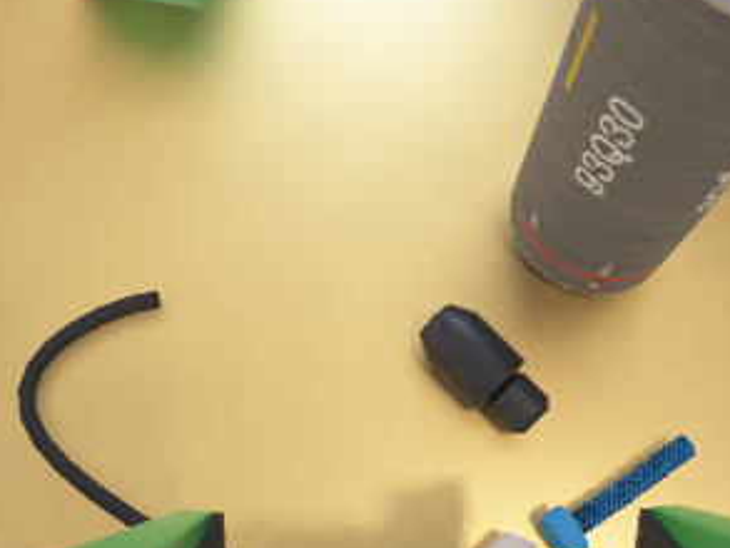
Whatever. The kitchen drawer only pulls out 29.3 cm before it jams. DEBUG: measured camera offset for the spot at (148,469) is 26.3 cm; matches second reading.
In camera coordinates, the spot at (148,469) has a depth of 26.3 cm.
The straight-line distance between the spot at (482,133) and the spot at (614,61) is 13.6 cm.
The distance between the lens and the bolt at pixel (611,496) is 24.8 cm.
